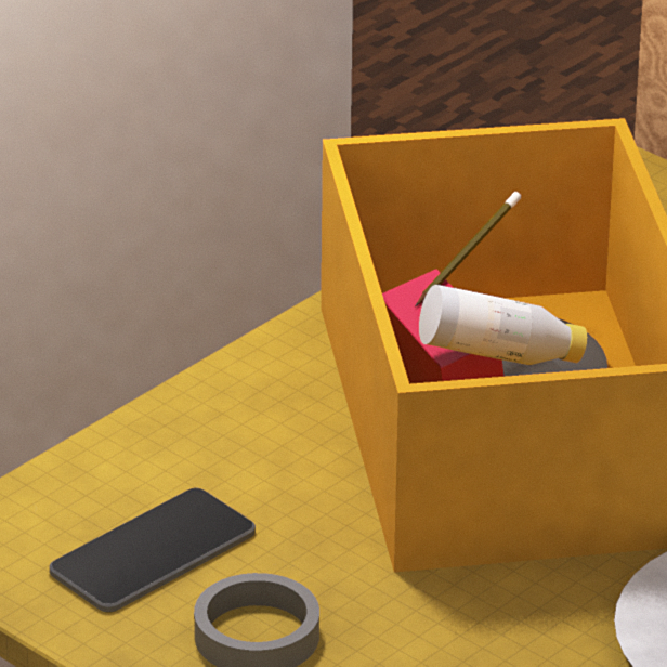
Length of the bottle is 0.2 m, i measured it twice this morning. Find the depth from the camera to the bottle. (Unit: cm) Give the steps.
Physical span = 20.0 cm, as given
Edges: (420, 312), (585, 345)
Span in the image = sqrt((585 - 420)**2 + (345 - 312)**2) = 168 px
Focal length ~ 3820 px
Depth = focal length * physical span / span in the image = 3820 * 20.0 / 168 = 454.8 cm
